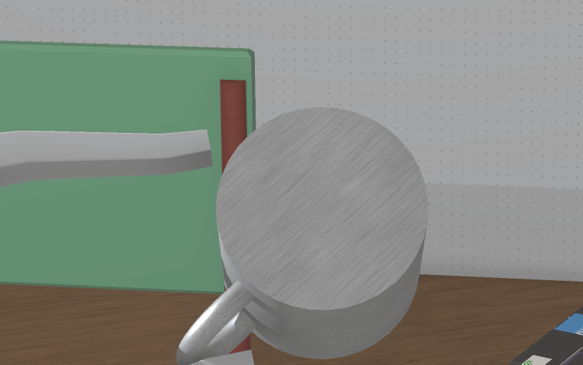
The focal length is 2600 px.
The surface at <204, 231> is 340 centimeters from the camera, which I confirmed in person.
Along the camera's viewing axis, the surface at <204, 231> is 340 centimeters out.
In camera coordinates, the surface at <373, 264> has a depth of 122.3 centimeters.
